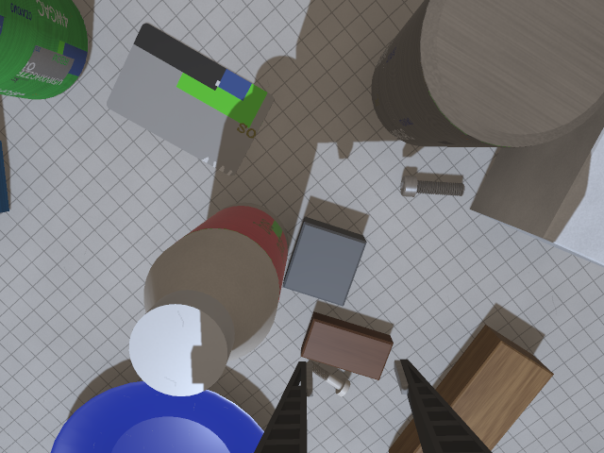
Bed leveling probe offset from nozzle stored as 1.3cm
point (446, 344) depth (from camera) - 28.4cm.
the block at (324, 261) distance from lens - 25.3cm.
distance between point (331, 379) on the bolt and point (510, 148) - 17.6cm.
